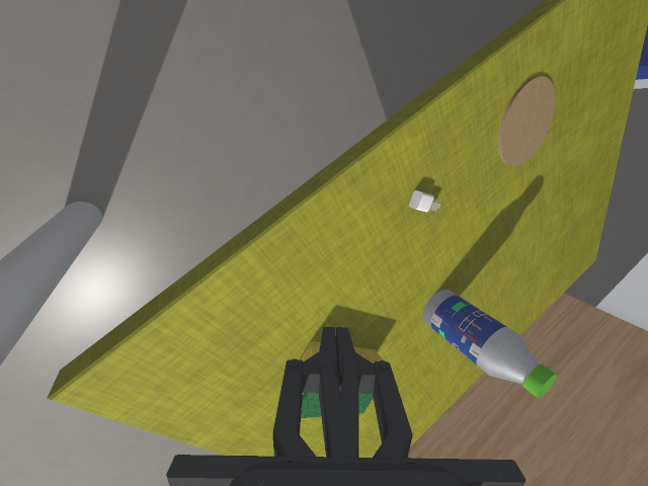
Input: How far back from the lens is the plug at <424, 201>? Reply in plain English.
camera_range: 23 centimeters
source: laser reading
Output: Based on your figure, 23 centimeters.
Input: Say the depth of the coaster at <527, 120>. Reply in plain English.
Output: Depth: 26.2 centimeters.
